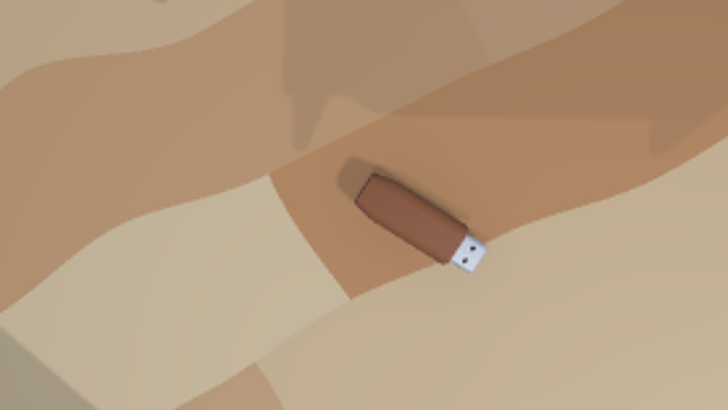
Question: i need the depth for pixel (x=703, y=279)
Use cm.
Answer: It's about 21.2 cm away.

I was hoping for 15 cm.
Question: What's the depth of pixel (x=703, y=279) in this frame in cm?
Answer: Estimated at 21.2 cm.

